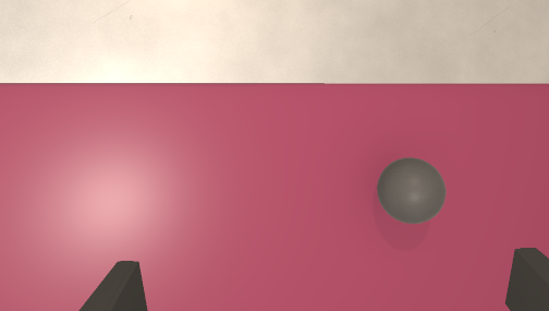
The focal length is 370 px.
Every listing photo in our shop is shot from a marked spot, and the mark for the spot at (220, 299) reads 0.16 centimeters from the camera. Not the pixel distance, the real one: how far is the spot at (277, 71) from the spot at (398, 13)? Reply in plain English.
I'd say 9 centimeters.
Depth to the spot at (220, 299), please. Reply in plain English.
I think there's been a mix-up: it looks like 23.2 centimeters, not 0.16 centimeters.
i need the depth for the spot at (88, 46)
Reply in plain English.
Looks like 20.1 centimeters.
